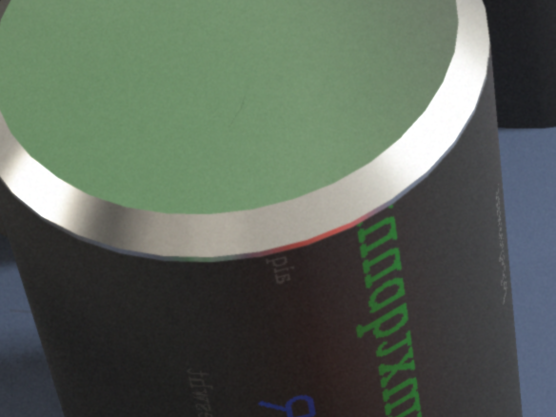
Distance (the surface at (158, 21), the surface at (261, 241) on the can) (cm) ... 4.2
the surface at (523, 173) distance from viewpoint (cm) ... 48.8
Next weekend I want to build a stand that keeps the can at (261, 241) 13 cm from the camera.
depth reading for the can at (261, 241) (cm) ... 34.4
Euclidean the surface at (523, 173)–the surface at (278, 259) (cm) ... 15
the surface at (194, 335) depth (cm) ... 35.8
